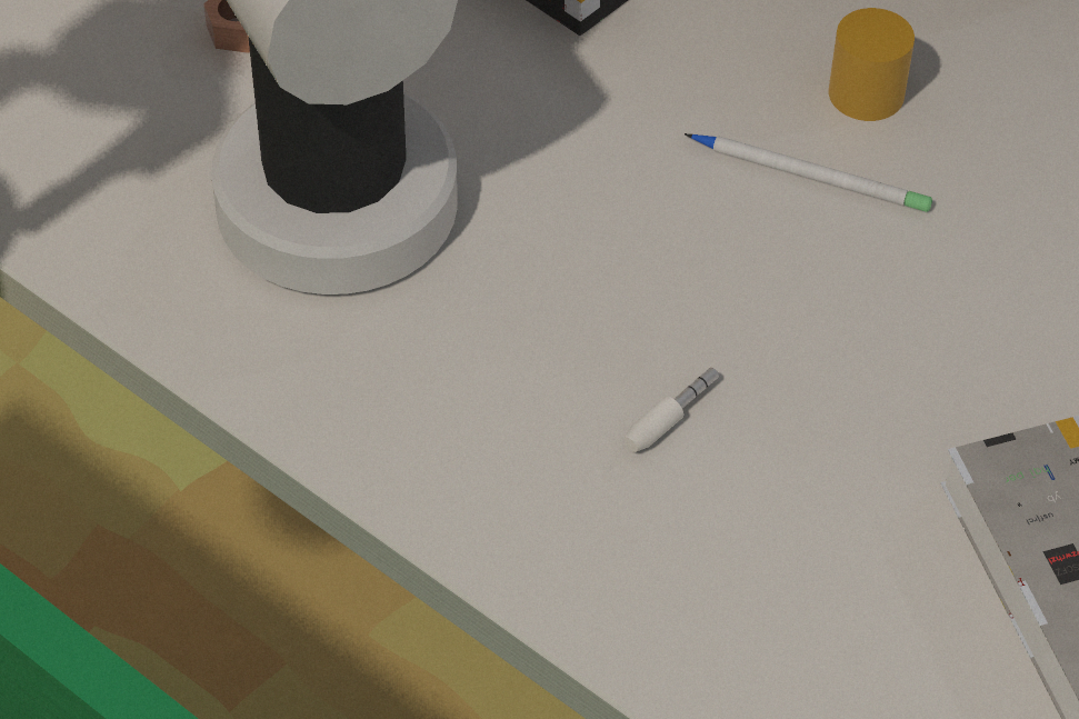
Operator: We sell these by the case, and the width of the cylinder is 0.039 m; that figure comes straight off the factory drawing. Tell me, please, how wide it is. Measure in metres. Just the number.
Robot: 0.039
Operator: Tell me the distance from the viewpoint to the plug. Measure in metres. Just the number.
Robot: 1.169
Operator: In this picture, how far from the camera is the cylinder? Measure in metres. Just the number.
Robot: 1.279
